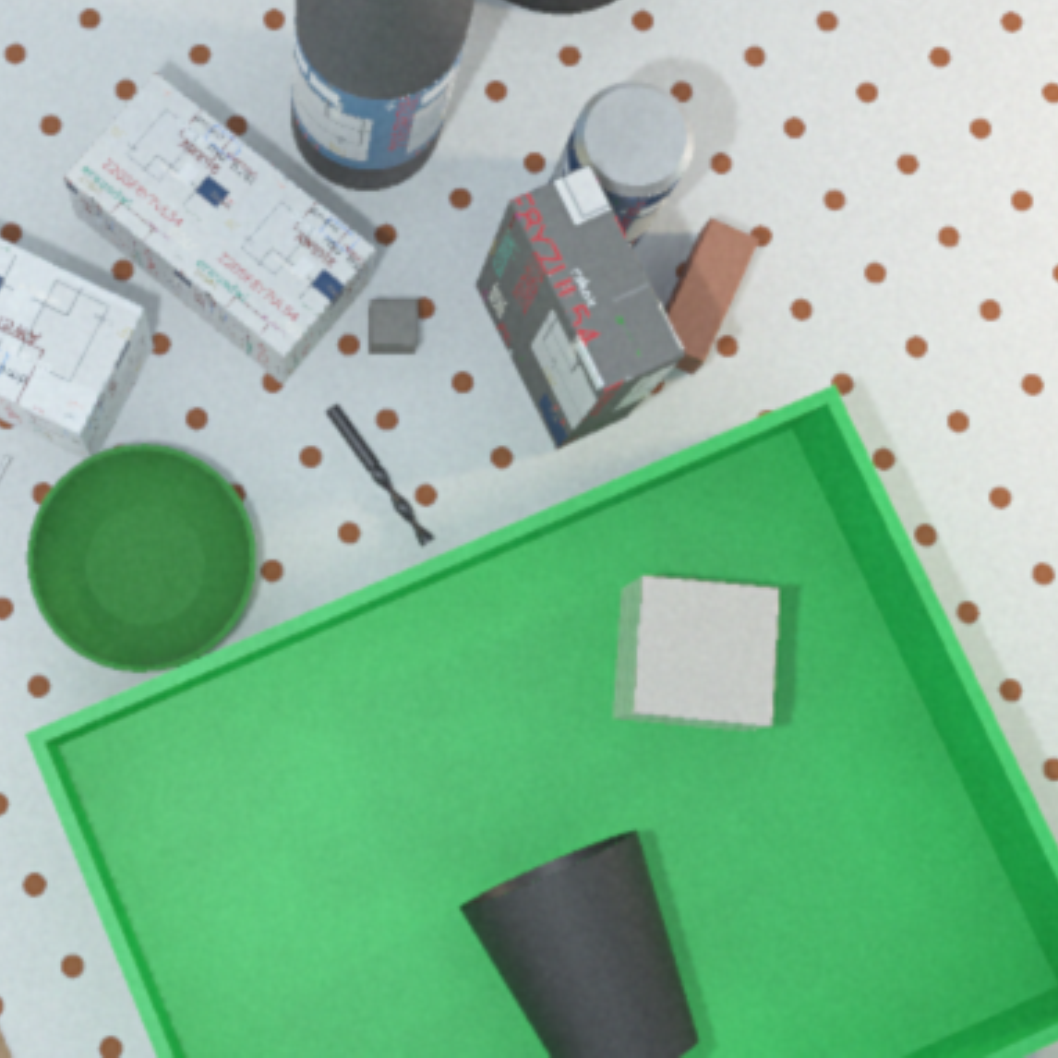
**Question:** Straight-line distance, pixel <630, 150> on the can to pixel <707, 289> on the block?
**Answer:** 4.8 inches.

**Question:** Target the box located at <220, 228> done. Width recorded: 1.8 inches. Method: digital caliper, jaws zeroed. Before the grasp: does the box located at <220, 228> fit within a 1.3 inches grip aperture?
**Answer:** No.

